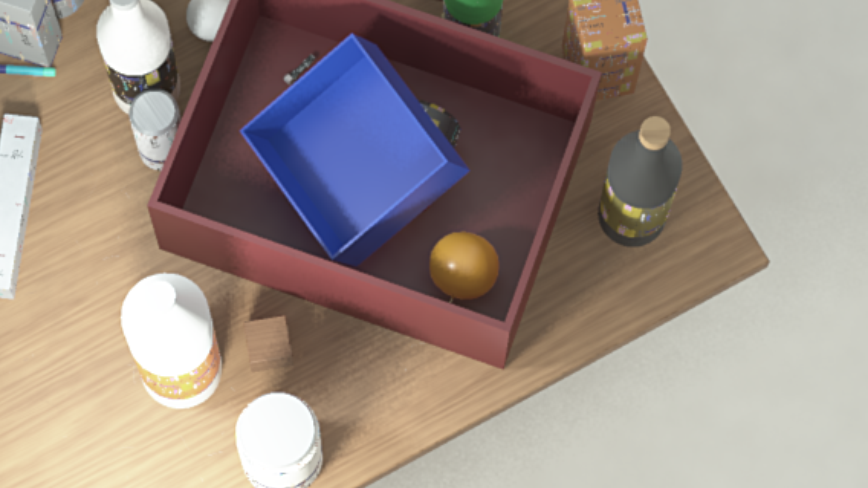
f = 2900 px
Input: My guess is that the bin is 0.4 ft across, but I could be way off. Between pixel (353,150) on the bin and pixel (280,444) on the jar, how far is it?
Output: Around 1.1 ft.
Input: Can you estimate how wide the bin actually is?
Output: Around 0.6 ft.
